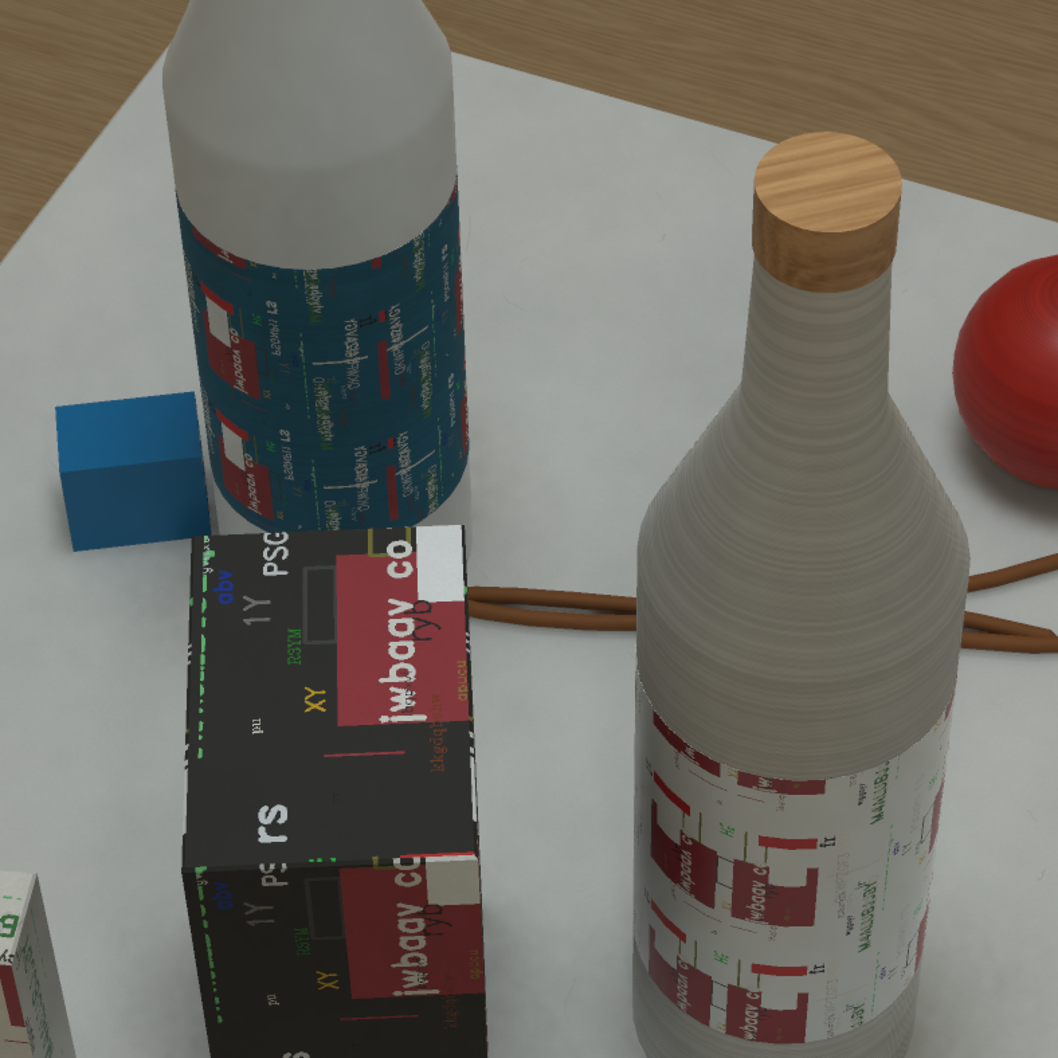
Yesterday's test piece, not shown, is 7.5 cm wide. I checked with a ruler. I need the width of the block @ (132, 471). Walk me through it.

Distance from the camera ≈ 101.2 cm
Opposite edges: (60, 479), (203, 463)
Size in the image = √((203 − 60)² + (479 − 463)²) = 144 px
Focal length ≈ 3430 px
Actual size = distance from the camera × size in the image / focal length = 101.2 × 144 / 3430 = 4.2 cm
